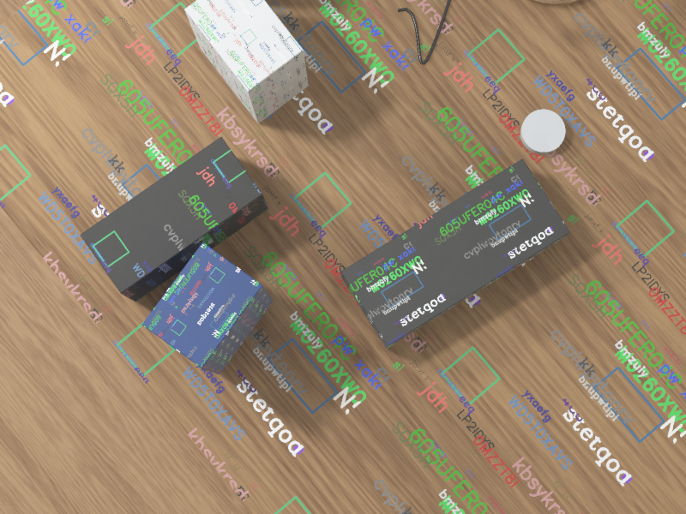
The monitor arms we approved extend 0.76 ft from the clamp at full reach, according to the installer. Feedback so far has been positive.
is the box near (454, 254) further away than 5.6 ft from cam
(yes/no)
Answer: No
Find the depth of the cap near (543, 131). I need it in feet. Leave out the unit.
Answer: 4.9
